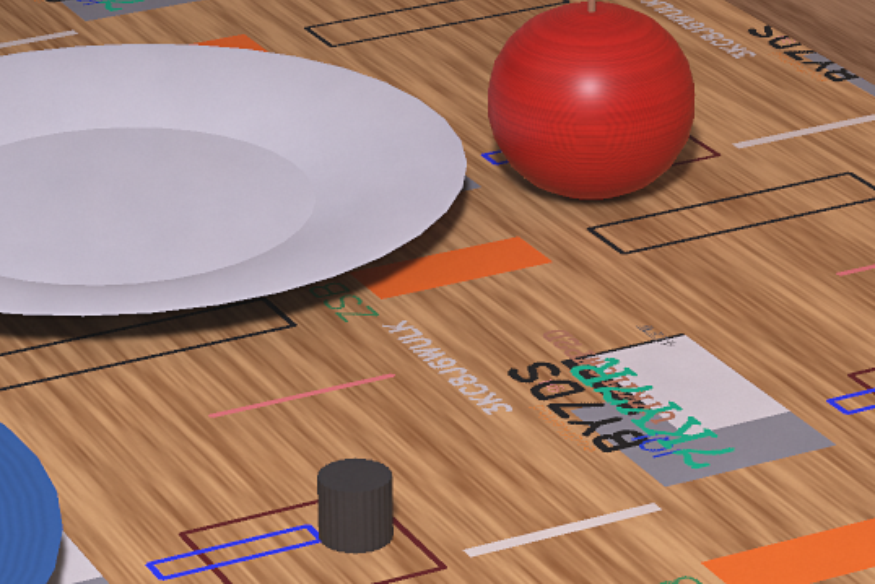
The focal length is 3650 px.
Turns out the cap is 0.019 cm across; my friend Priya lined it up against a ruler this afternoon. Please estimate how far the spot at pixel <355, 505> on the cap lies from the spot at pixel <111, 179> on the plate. 0.257 m
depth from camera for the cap 0.935 m
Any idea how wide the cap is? 0.019 cm can't be right. It looks like about 0.019 m.
